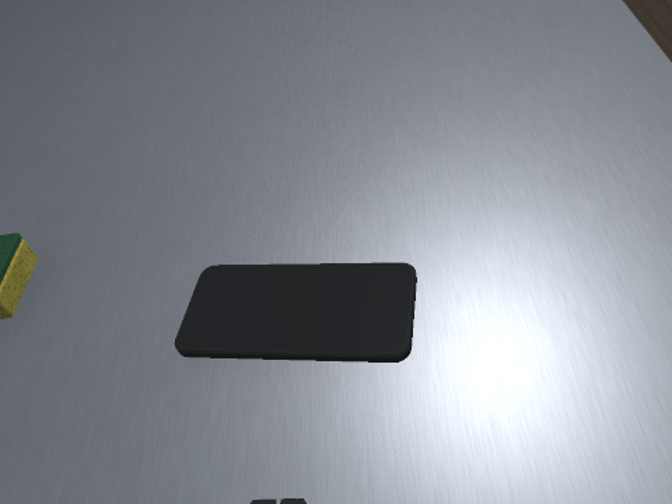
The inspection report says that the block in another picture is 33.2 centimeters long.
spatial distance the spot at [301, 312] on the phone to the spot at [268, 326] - 2.2 centimeters
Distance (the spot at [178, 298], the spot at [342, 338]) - 12.4 centimeters
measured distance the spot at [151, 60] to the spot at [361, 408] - 48.2 centimeters
